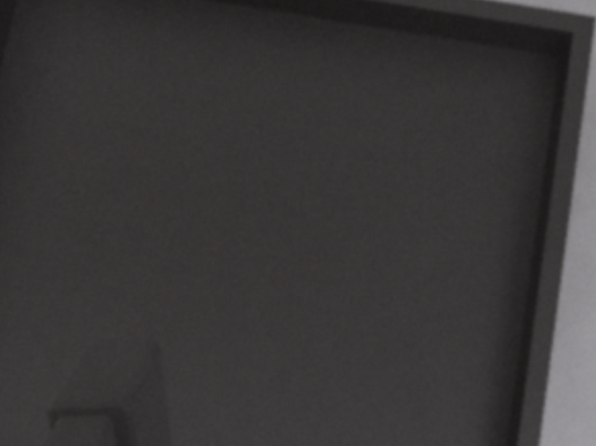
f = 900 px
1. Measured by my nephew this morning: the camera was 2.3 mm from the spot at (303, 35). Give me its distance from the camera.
About 200 mm, going by the photo. Is 2.3 mm a typo?
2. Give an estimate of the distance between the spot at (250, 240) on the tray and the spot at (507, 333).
Roughly 58 mm.
